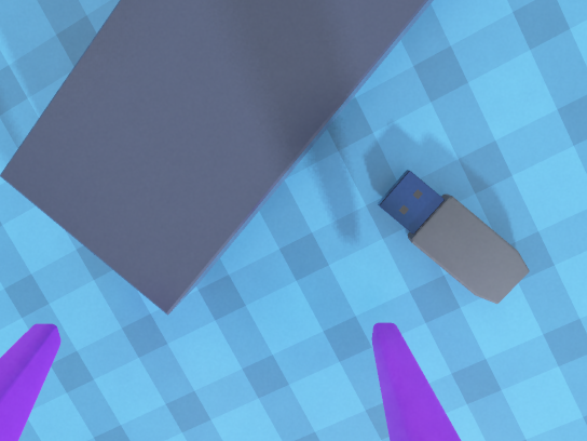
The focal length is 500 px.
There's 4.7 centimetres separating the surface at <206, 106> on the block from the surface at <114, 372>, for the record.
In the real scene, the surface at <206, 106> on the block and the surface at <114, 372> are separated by 4.7 centimetres, point to point.
